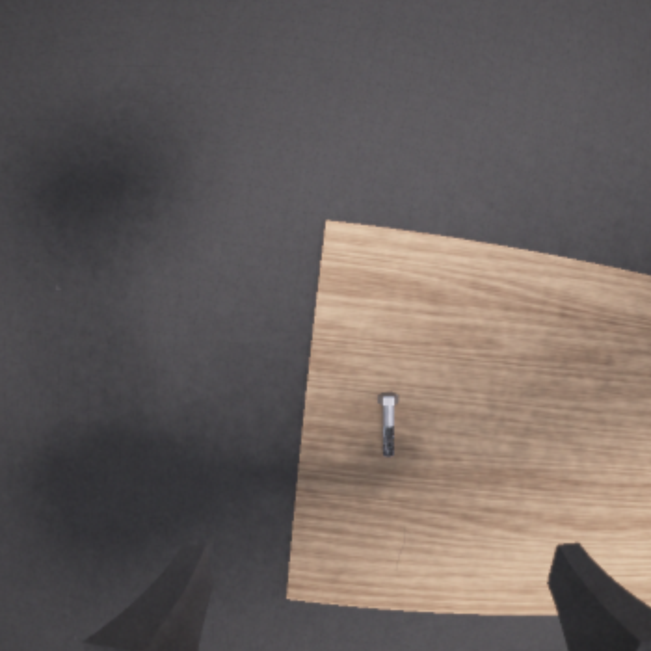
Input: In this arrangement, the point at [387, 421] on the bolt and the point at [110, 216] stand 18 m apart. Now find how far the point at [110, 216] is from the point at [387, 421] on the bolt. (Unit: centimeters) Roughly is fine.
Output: 18 m can't be right. It looks like about 18 centimetres.
